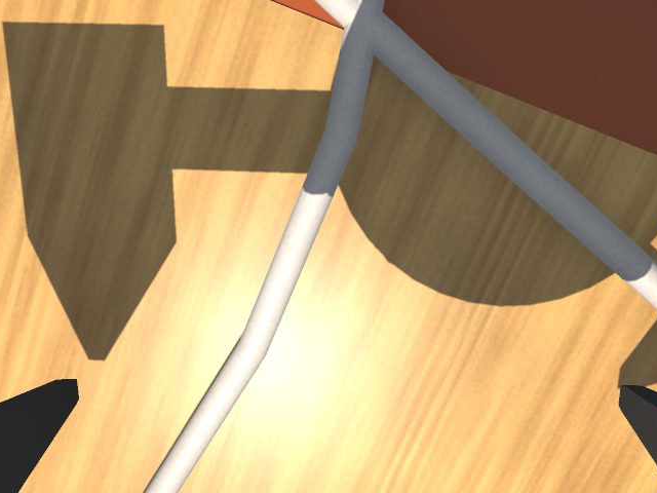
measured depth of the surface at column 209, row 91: 113 millimeters
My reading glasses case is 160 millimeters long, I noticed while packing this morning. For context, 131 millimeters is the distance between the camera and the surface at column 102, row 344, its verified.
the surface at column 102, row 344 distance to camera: 131 millimeters
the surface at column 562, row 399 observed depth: 125 millimeters
